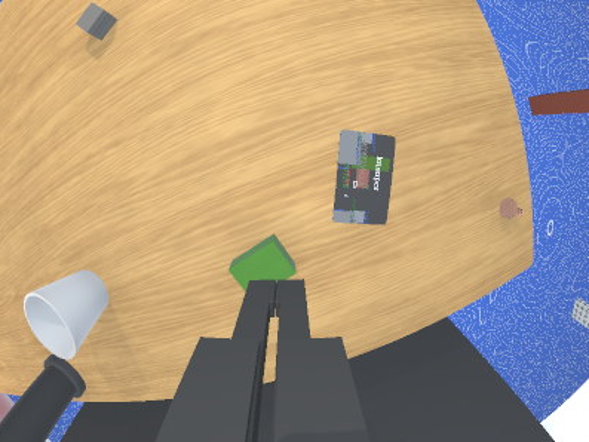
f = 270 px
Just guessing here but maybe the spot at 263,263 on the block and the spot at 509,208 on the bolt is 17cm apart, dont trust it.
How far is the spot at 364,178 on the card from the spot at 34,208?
About 40.2cm.
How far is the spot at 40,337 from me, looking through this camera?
Roughly 18.2cm from the viewpoint.
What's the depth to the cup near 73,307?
About 19.3cm from the camera.
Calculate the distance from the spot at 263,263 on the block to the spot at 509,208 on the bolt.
Somewhere around 27.4cm.
